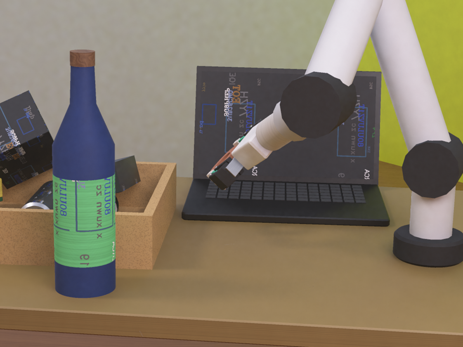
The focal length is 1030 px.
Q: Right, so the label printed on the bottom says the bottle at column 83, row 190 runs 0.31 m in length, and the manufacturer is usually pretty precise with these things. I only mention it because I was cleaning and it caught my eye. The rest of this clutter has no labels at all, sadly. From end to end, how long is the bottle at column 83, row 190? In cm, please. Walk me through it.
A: Actual size ≈ 31.0 cm (given)
Answer: 31.0 cm
